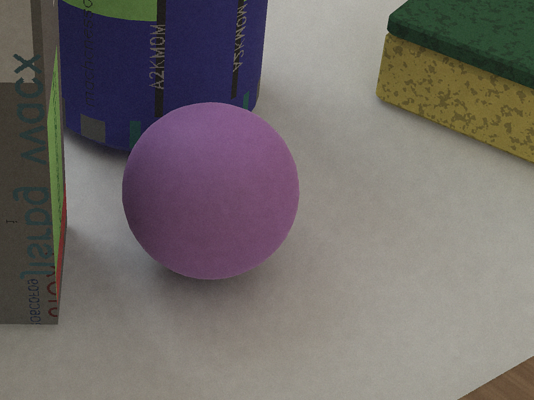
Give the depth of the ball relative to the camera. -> 26.7 cm
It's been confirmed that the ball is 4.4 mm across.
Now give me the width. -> I think there's been a mix-up: it looks like 4.4 cm, not 4.4 mm.
